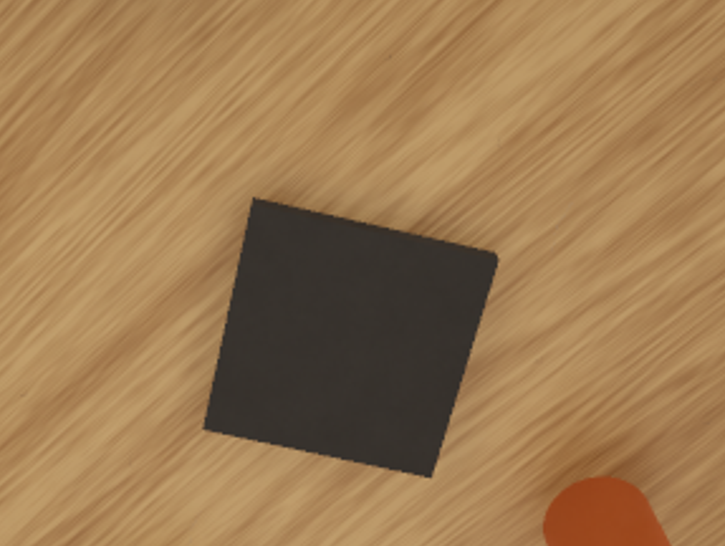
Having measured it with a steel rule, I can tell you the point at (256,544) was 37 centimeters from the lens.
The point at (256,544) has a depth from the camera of 37 centimeters.
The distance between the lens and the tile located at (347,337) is 34 centimeters.
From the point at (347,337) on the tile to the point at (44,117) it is 10.7 centimeters.
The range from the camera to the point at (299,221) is 32.8 centimeters.
